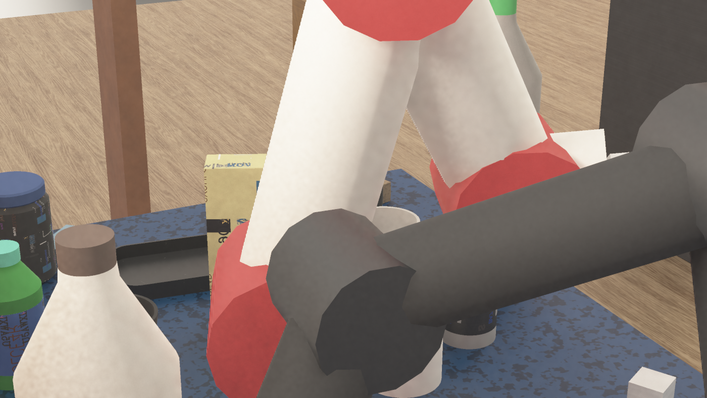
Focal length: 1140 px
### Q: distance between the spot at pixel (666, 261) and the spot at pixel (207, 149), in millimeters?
Approximately 1486 millimeters.

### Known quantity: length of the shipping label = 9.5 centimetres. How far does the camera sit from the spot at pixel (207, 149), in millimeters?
3608 millimeters, roughly.

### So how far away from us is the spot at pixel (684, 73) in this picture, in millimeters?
Depth: 2751 millimeters.

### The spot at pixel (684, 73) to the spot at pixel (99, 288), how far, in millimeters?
Estimated: 2383 millimeters.

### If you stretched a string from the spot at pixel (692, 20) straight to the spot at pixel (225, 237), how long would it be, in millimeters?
approx 1918 millimeters

